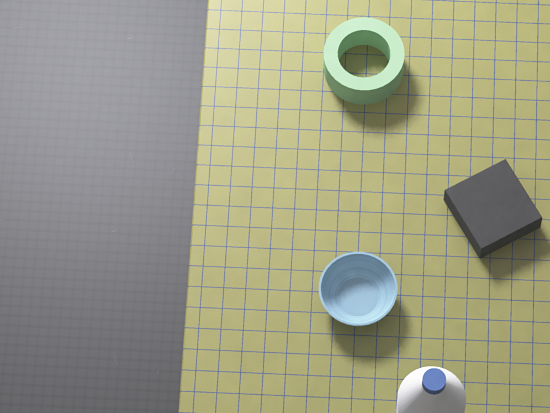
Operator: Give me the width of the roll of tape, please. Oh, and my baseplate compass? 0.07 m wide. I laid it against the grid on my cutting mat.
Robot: roughly 0.11 m
